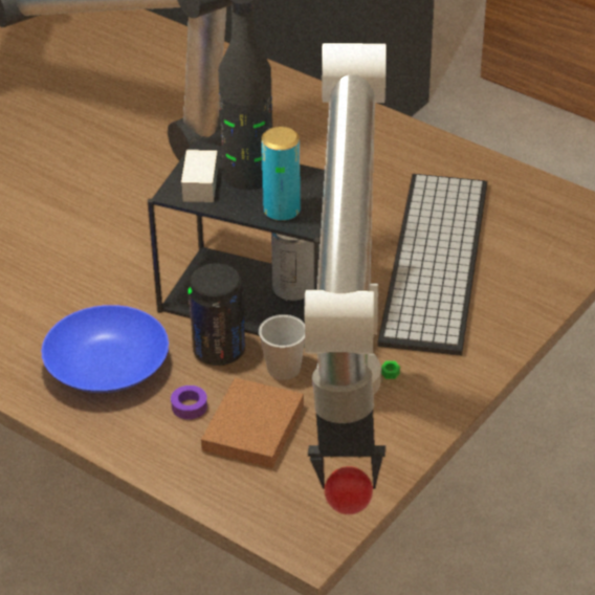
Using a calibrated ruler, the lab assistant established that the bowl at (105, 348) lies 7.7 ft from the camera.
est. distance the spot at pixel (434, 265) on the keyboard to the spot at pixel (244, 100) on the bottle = 1.4 ft
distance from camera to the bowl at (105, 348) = 7.7 ft
